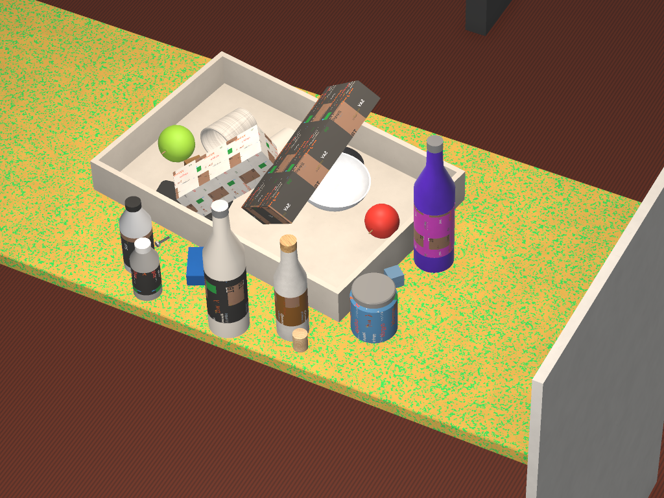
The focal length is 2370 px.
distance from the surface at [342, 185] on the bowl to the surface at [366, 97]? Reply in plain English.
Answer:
Taking depth into account, the surface at [342, 185] on the bowl and the surface at [366, 97] are 0.28m apart.
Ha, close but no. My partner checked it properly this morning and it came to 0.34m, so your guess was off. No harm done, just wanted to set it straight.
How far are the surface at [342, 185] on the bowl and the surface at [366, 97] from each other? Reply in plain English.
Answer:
The distance from the surface at [342, 185] on the bowl to the surface at [366, 97] is 0.34m.
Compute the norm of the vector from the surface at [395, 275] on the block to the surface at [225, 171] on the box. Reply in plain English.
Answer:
The segment joining the surface at [395, 275] on the block and the surface at [225, 171] on the box has a length of 0.45m.
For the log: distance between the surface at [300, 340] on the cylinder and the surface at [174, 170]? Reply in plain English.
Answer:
Measured in 3D, the distance from the surface at [300, 340] on the cylinder to the surface at [174, 170] is 0.65m.
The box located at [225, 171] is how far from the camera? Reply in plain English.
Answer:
The camera is separated from the box located at [225, 171] by 5.32m.
